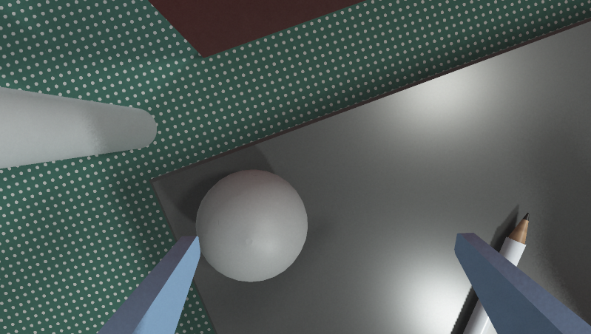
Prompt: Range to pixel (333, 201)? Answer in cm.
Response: ~21.6 centimetres

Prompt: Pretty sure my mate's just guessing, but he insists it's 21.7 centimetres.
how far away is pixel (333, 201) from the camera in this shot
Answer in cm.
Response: ~21.6 centimetres

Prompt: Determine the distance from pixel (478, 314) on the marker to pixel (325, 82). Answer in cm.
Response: ~66.9 centimetres

